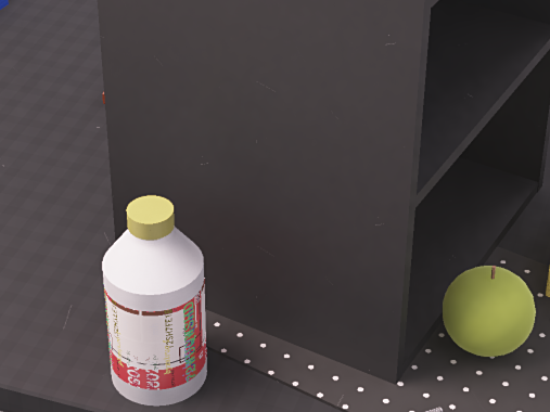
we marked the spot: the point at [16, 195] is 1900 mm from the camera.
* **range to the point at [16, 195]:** 1900 mm
